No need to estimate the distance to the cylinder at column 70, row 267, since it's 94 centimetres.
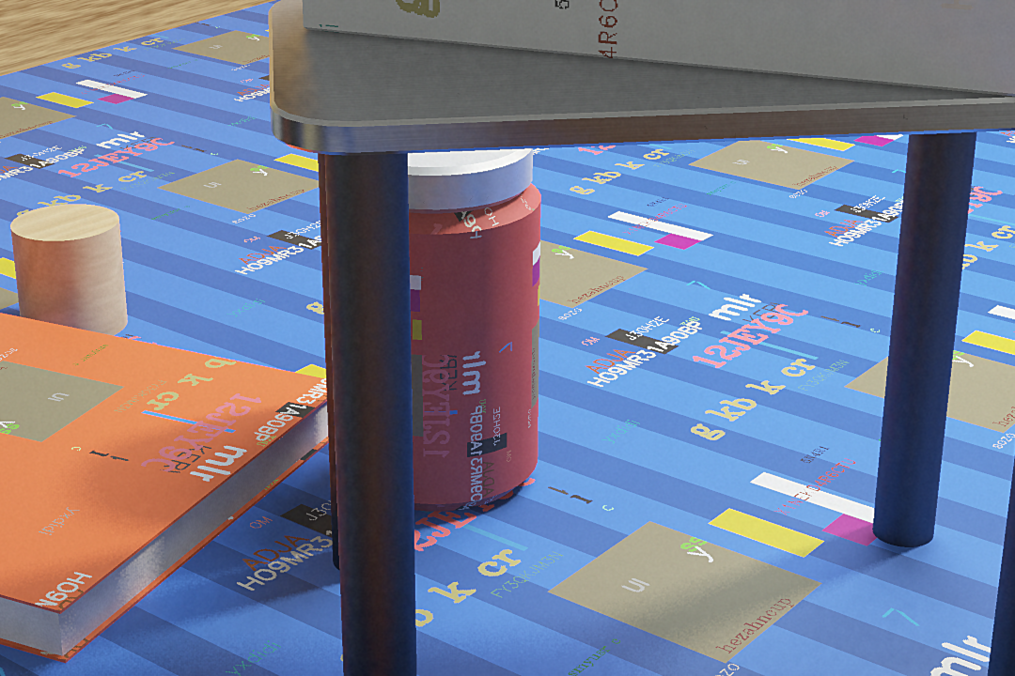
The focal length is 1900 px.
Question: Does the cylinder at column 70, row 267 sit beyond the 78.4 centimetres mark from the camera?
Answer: Yes.

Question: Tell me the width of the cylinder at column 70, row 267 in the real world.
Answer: ~5.3 centimetres.

